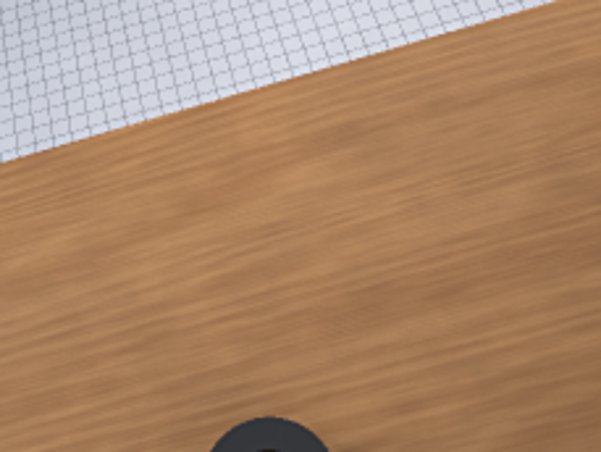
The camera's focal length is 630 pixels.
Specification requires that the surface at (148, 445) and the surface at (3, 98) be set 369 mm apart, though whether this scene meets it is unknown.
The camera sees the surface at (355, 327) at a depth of 317 mm.
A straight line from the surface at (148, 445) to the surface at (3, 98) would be 1110 mm long.
